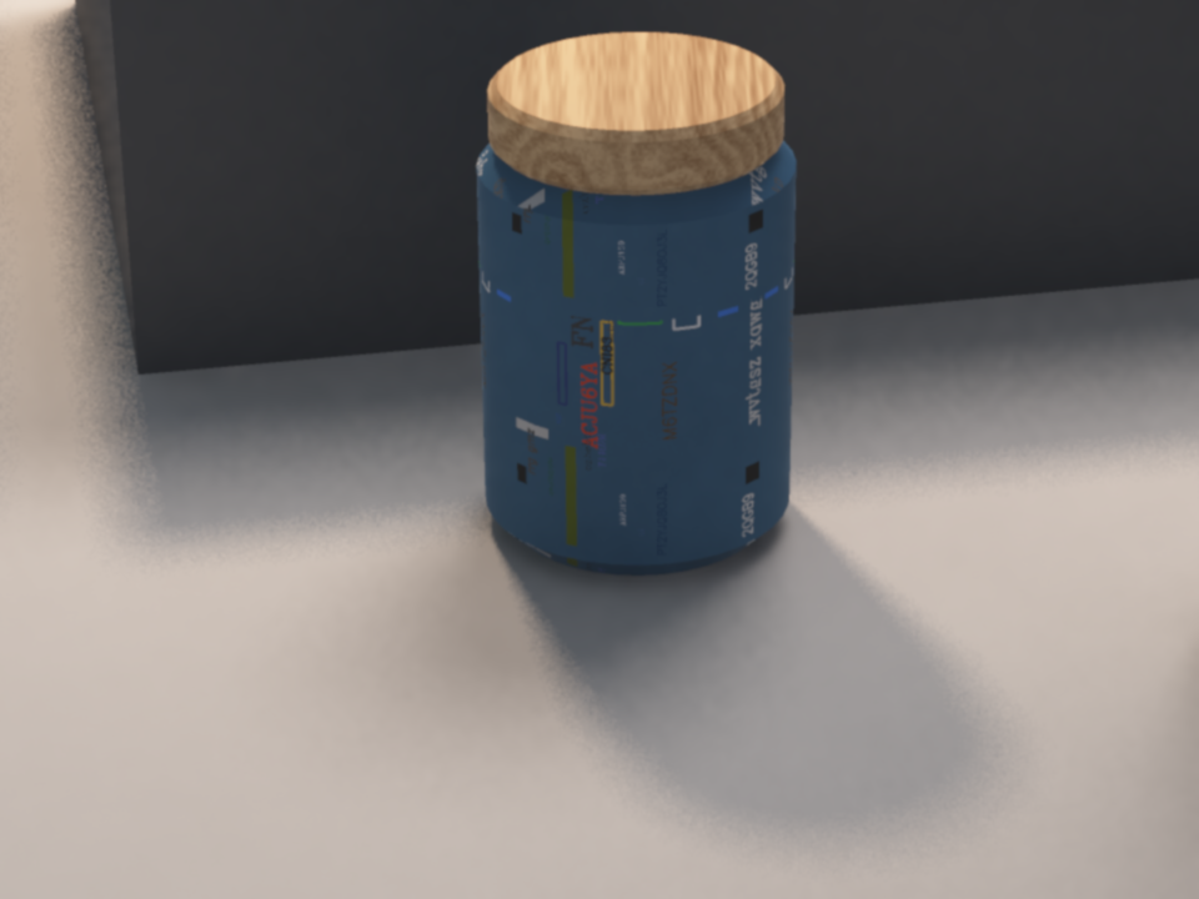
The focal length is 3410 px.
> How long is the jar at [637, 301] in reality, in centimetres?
It comes to about 12.4 cm.
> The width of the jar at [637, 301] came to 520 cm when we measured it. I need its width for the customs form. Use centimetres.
I think there's been a mix-up: it looks like 7 cm, not 520 cm.
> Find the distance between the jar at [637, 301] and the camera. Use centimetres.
Close to 74.5 cm.
